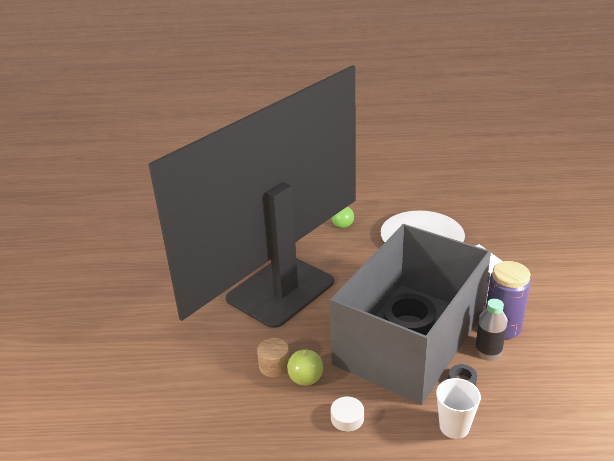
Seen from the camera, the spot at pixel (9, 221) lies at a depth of 183.4 cm.
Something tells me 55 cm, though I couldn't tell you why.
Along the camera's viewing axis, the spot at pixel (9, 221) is 183.4 cm out.
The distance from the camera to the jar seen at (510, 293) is 129.5 cm.
